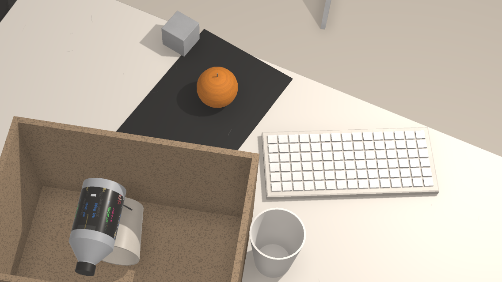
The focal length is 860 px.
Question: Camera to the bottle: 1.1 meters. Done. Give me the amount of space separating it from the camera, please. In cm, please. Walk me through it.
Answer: Distance from the camera = 110.0 cm, as given
There's nothing to calculate: the depth is 110.0 cm.
